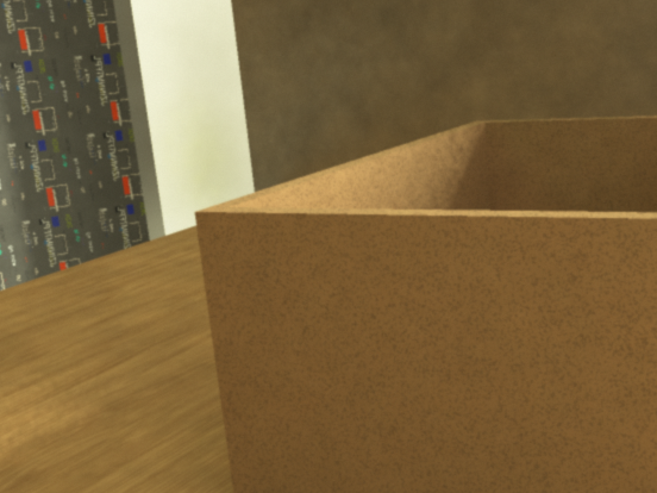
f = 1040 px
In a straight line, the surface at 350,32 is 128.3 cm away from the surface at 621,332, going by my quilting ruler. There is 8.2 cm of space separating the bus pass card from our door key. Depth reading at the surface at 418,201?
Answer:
90.4 cm.
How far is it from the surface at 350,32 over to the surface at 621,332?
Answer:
128.3 cm.
